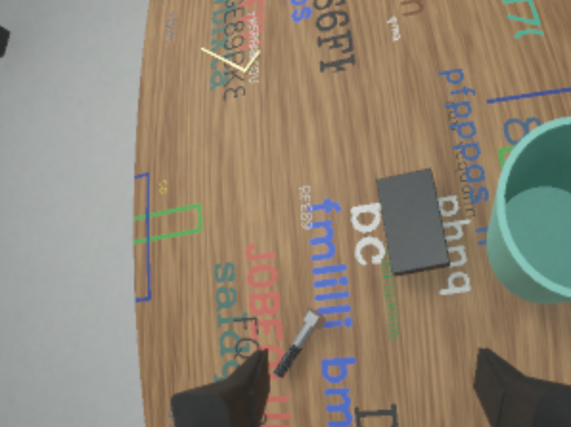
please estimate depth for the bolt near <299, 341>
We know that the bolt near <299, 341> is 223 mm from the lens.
That's 223 mm.
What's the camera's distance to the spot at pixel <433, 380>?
The camera is 202 mm from the spot at pixel <433, 380>.
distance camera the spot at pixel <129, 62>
That's 1190 mm.
